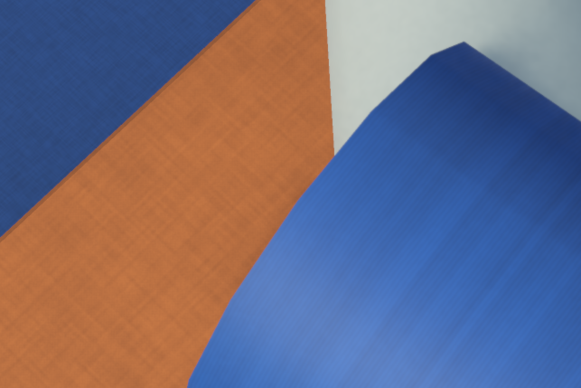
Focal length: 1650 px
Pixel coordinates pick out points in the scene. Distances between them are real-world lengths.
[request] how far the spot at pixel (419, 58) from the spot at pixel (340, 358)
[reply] approximately 46 millimetres
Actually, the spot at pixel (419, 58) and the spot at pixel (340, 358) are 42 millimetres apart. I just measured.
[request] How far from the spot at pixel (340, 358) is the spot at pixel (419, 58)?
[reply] 42 millimetres
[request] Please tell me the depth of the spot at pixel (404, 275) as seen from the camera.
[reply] approximately 139 millimetres
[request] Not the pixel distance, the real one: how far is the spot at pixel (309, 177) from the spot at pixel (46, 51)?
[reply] approximately 678 millimetres
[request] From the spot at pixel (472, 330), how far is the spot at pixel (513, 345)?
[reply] approximately 4 millimetres
